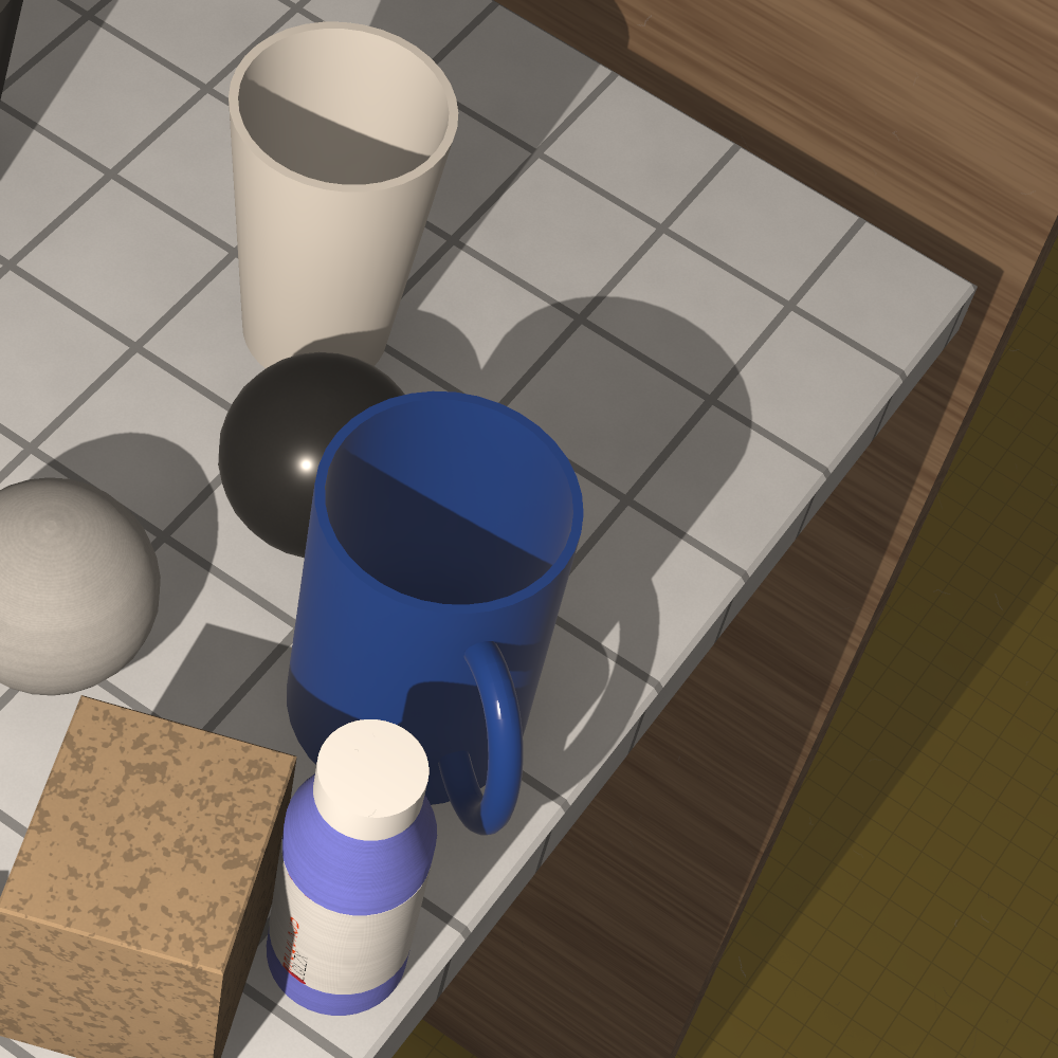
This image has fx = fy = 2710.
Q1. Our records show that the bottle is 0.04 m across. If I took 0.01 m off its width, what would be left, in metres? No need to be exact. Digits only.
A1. 0.03

